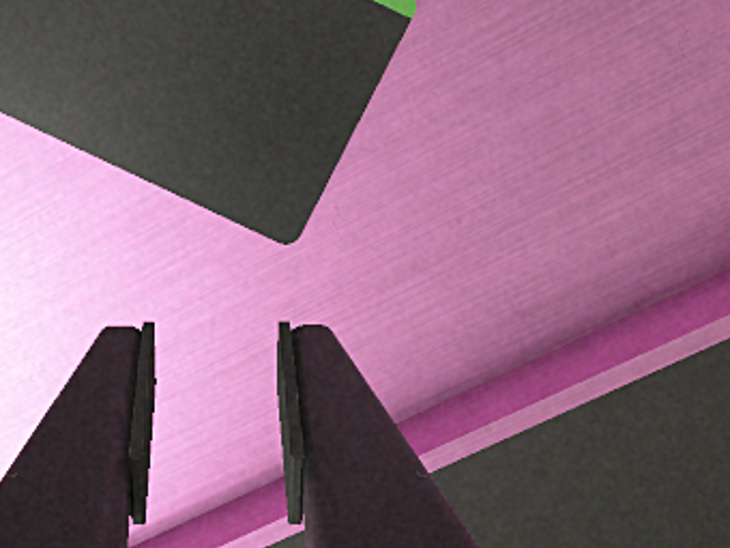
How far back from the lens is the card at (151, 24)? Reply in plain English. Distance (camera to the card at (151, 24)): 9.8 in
The distance from the camera to the card at (151, 24) is 9.8 in.

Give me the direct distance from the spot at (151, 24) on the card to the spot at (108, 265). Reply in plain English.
Taking depth into account, the spot at (151, 24) on the card and the spot at (108, 265) are 2.4 in apart.

